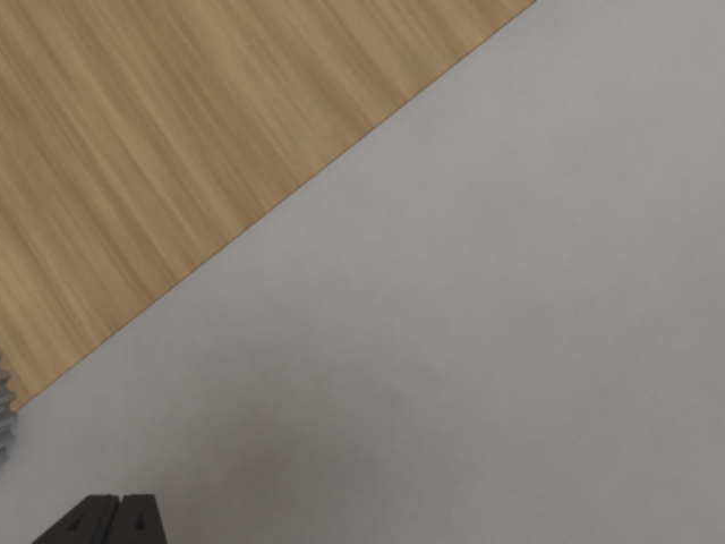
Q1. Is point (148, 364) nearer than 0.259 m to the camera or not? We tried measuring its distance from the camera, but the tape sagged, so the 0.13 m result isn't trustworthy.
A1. yes

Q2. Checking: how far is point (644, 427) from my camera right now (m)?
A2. 0.139 m

